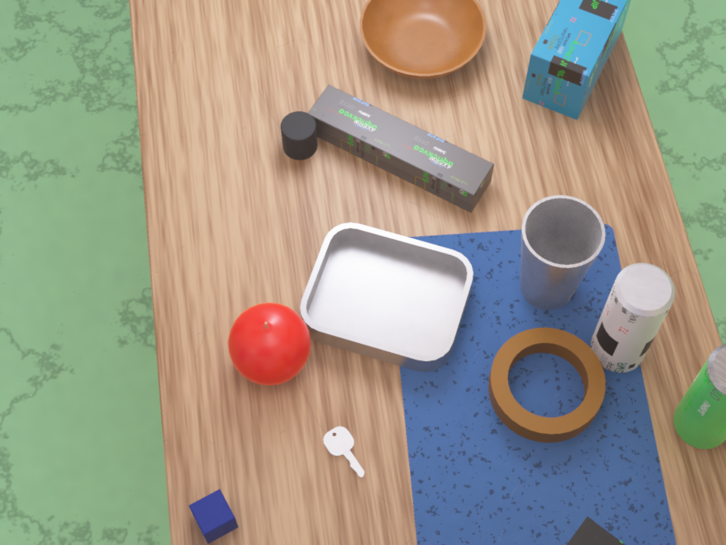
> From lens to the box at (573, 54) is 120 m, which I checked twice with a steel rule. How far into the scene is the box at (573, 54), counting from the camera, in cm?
It looks closer to 123.3 cm, so I'd double-check that 120 m.
